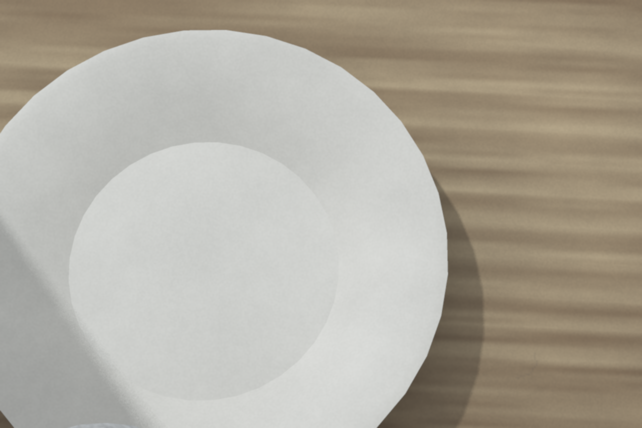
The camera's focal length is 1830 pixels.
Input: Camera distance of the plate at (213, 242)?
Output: around 53.9 centimeters
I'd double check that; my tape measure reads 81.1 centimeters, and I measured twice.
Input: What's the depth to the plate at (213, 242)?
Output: 81.1 centimeters
